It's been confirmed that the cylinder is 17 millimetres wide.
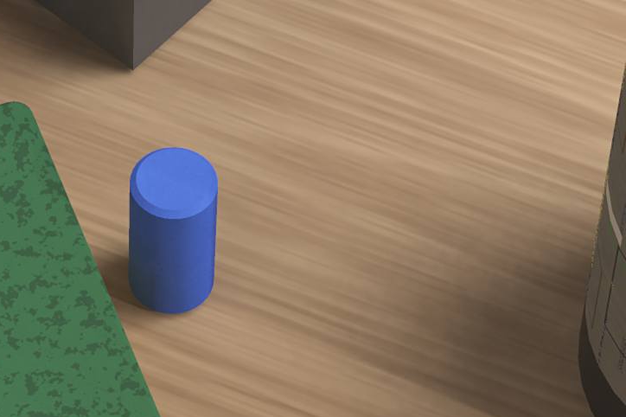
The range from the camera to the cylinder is 827 millimetres.
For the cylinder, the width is 17 millimetres.
